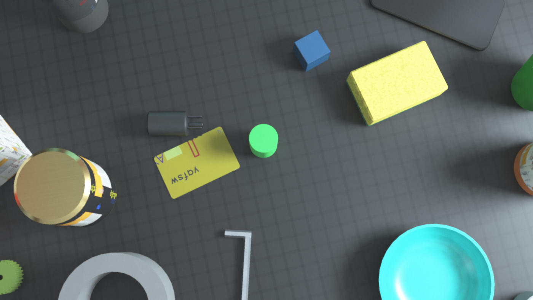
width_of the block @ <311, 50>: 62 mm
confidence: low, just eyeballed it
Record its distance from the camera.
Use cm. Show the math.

Physical size ≈ 3.6 cm
Opposite edges: (297, 58), (324, 42)
Size in the image = √((324 - 297)² + (58 - 42)²) = 31 px
Focal length ≈ 580 px
Depth = focal length × physical size / size in the image = 580 × 3.6 / 31 = 67.4 cm
